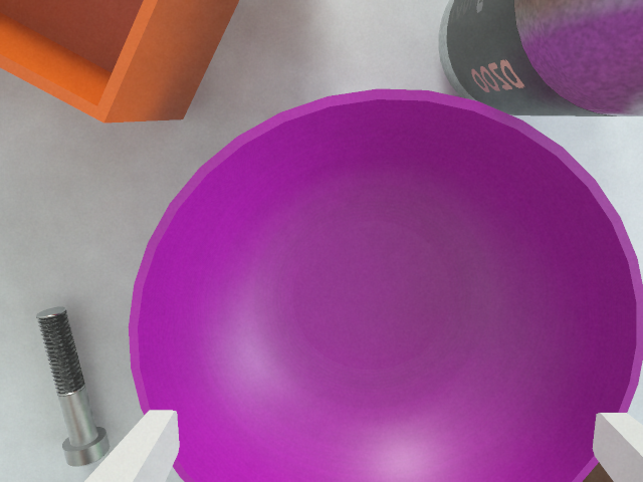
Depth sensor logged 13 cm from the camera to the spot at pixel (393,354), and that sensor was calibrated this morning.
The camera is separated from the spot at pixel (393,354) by 13 cm.
